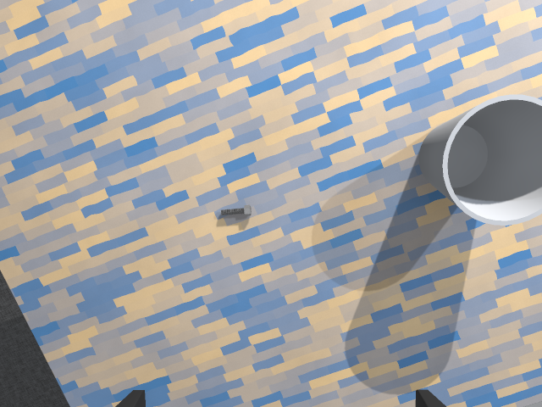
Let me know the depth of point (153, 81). It's about 30.9 centimetres away.
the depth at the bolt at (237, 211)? It's roughly 31.8 centimetres from the lens.
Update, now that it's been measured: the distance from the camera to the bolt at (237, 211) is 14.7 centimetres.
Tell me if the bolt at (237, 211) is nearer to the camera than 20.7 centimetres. yes
